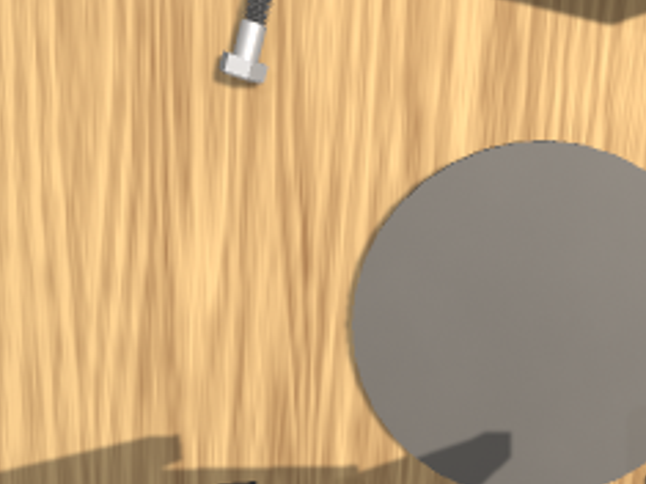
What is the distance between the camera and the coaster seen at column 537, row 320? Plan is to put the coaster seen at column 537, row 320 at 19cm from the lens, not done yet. 18.8cm
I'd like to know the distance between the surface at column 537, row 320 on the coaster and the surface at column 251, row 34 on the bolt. 9.6cm
